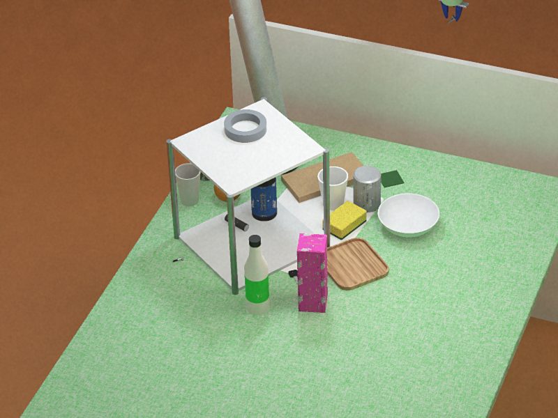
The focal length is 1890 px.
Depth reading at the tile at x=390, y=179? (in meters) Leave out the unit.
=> 5.2
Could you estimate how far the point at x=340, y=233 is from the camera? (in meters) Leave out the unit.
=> 5
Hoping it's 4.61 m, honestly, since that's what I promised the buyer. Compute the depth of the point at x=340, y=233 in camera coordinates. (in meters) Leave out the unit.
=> 5
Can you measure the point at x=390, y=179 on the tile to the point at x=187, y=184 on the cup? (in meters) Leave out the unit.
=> 0.57
